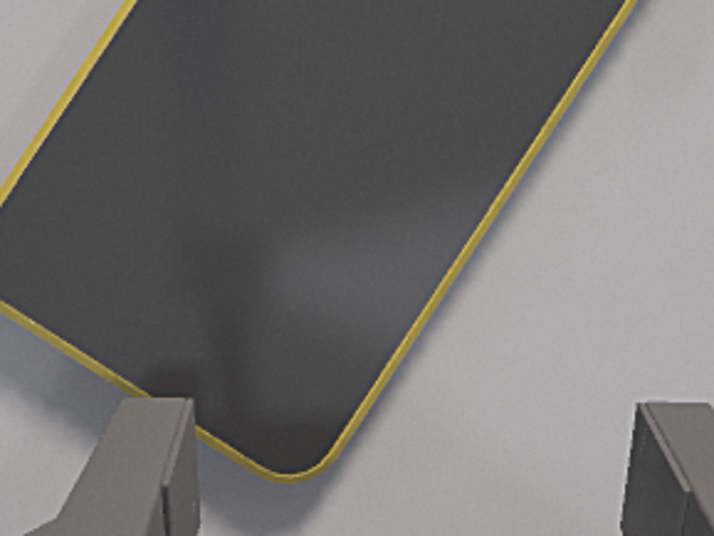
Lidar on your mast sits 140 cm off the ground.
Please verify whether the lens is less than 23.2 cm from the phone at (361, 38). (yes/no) yes
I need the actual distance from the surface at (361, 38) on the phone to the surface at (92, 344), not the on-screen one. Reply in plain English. It comes to 6.9 cm.
